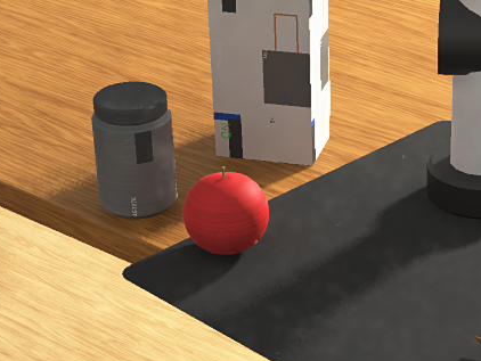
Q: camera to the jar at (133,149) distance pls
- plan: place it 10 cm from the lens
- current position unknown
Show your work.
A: Real span ≈ 12.1 cm
Opposite edges: (129, 82), (138, 218)
Span in the image = √((138 − 129)² + (218 − 82)²) = 136 px
Focal length ≈ 1580 px
Depth = focal length × real span / span in the image = 1580 × 12.1 / 136 = 140.6 cm
